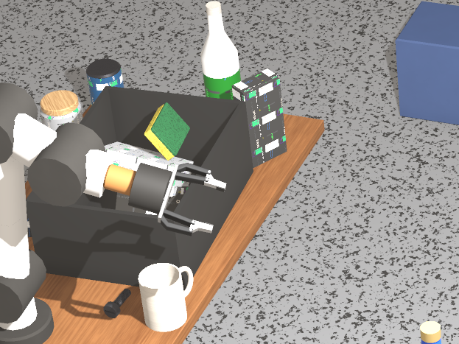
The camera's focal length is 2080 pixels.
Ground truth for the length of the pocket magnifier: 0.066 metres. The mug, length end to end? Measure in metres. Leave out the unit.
0.12

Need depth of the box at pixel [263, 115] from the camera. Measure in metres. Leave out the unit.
4.15

